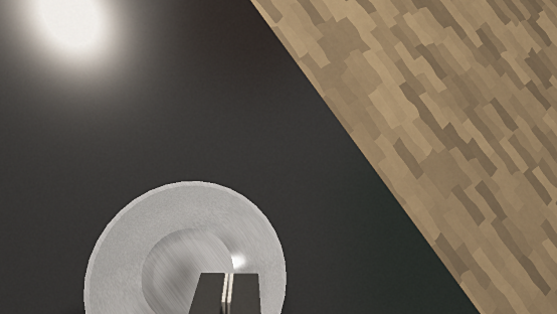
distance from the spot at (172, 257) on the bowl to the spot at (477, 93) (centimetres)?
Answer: 158.6
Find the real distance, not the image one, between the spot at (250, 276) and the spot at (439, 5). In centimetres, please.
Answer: 176.8
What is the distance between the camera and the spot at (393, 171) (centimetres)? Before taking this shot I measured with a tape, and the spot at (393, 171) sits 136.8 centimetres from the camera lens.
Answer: 136.8
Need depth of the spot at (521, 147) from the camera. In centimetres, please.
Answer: 159.8
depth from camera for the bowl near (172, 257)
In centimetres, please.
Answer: 27.5
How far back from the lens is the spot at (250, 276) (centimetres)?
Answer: 14
